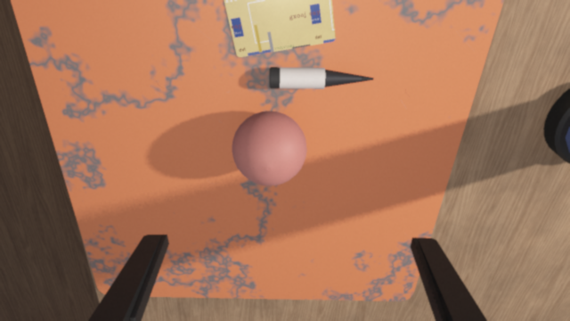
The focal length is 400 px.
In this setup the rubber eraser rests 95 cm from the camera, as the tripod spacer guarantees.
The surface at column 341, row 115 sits 38 cm from the camera.
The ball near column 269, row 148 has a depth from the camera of 32 cm.
